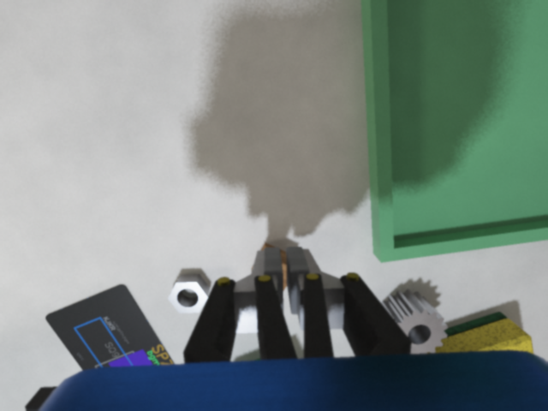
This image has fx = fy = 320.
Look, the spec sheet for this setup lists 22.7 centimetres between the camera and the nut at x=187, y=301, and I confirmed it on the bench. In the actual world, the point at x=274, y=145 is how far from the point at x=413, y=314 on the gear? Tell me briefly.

I get 14.7 centimetres.

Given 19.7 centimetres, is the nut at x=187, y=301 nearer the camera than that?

nope

